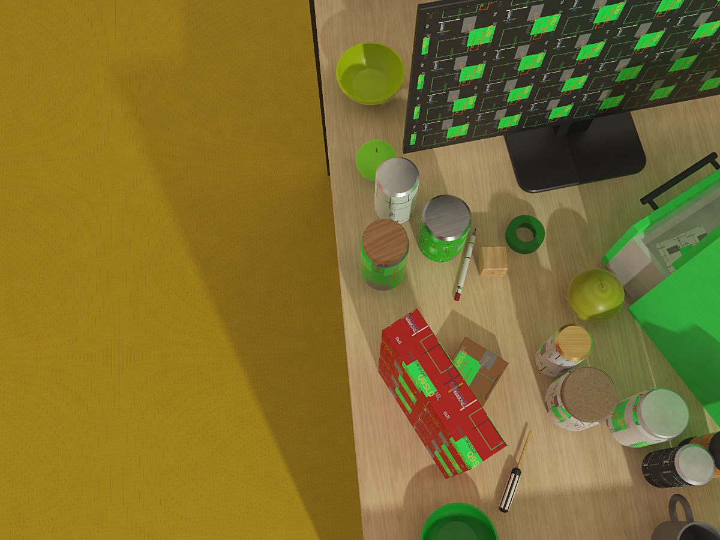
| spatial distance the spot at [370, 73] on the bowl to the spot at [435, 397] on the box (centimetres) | 66.6 |
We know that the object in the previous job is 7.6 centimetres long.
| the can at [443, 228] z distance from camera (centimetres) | 112.5 |
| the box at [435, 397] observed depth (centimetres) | 87.6 |
